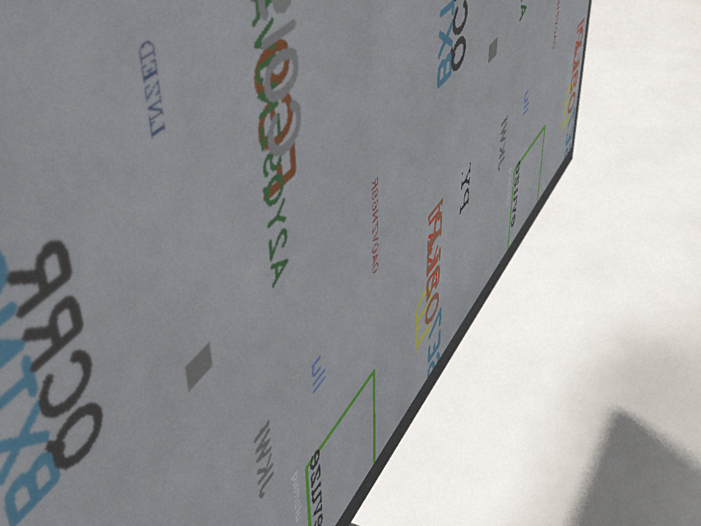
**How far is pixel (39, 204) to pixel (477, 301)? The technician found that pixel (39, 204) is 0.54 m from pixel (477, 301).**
0.54 m.

